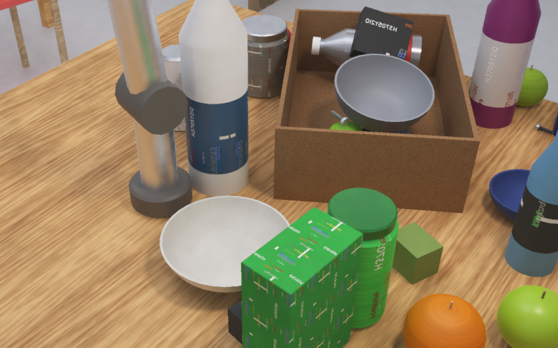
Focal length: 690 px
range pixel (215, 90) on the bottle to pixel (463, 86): 36.4 cm
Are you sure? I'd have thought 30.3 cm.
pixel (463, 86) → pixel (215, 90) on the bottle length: 36.4 cm
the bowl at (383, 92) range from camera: 108.9 cm
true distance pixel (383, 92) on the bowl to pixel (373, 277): 42.3 cm
